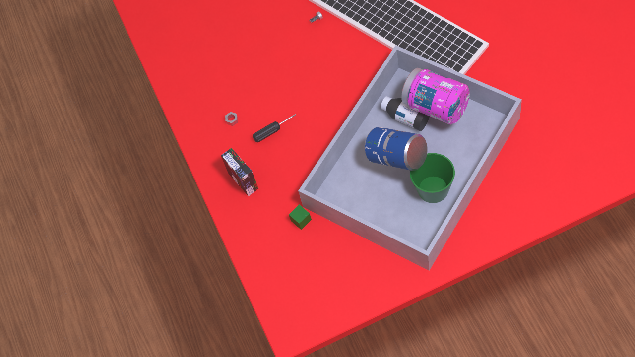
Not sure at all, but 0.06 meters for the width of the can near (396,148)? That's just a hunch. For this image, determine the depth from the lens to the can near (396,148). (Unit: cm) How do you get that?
Physical size ≈ 7.2 cm
Opposite edges: (392, 166), (399, 130)
Apparent size = √((399 - 392)² + (166 - 130)²) = 37 px
Focal length ≈ 1050 px
Distance from the camera = focal length · physical size / apparent size = 1050 · 7.2 / 37 = 204.3 cm
